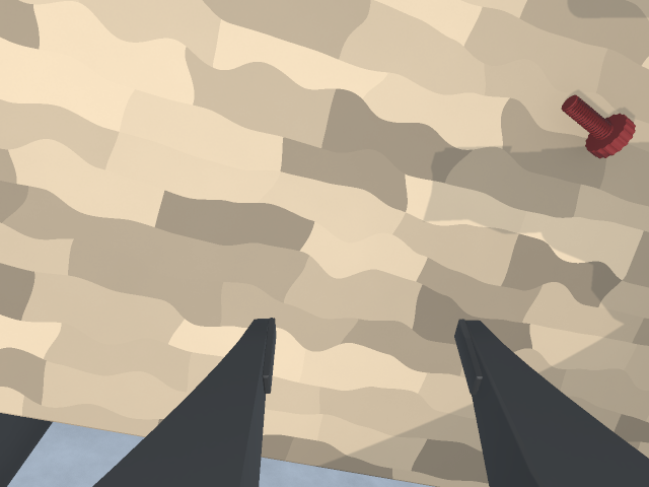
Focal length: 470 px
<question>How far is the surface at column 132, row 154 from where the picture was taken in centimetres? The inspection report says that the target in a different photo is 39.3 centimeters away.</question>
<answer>18.9 centimeters</answer>
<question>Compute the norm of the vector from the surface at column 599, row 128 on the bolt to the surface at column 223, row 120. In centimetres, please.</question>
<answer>15.7 centimeters</answer>
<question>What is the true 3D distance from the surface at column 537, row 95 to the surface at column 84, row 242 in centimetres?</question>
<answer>20.2 centimeters</answer>
